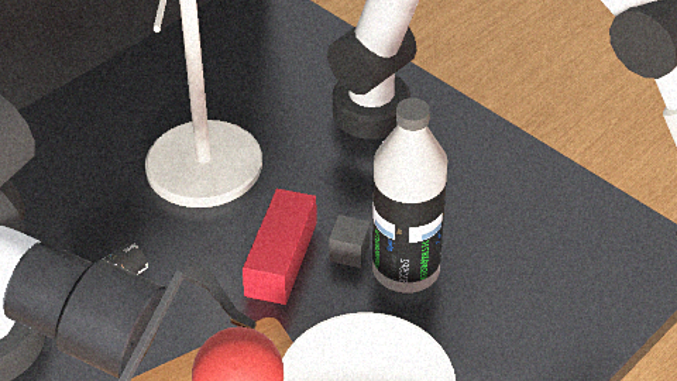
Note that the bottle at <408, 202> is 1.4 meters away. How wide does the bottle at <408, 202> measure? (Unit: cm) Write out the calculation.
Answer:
Distance from the camera ≈ 140.0 cm (given)
Endpoints: (374, 194), (445, 196)
Apparent size = √((445 − 374)² + (196 − 194)²) = 71 px
Focal length ≈ 1270 px
Real size = distance from the camera × apparent size / focal length = 140.0 × 71 / 1270 = 7.8 cm
